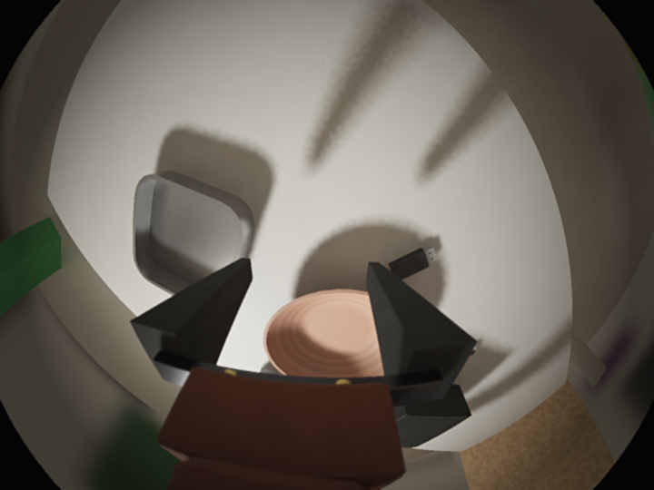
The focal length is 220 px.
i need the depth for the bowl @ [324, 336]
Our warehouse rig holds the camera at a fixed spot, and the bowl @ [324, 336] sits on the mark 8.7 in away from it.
8.7 in

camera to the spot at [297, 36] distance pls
4.7 in

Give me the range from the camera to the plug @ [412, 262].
7.1 in

